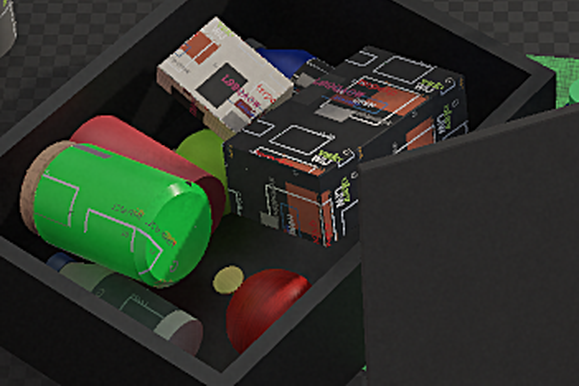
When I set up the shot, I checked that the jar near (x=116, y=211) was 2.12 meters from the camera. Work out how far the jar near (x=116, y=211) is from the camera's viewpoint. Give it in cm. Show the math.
Depth = 212.0 cm (as stated)
No estimate is needed, so the answer is 212.0 cm.
